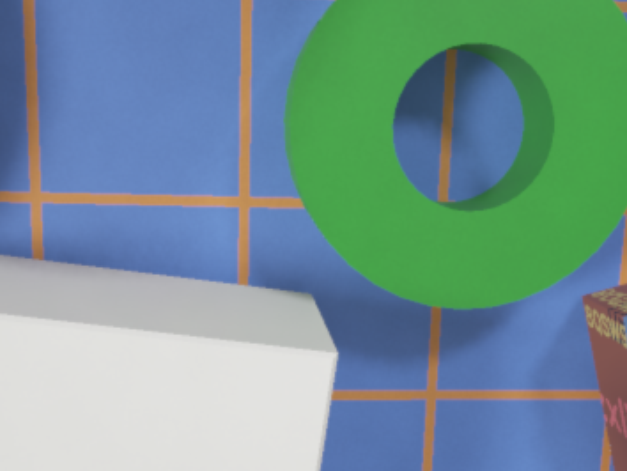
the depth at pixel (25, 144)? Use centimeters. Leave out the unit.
18.8
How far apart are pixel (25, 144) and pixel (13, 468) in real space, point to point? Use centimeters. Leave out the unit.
7.2
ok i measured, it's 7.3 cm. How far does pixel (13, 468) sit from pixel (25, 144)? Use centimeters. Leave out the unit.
7.3
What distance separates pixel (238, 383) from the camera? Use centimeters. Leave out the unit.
14.8
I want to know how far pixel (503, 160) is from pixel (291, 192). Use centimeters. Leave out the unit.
4.8
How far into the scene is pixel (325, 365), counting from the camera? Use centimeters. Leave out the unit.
14.9
